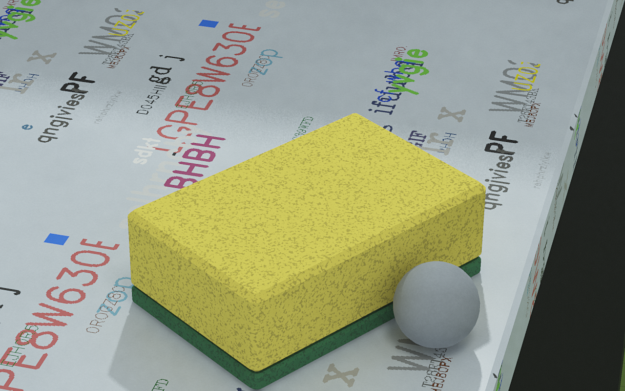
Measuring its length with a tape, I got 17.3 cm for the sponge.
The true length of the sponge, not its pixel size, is 17.3 cm.
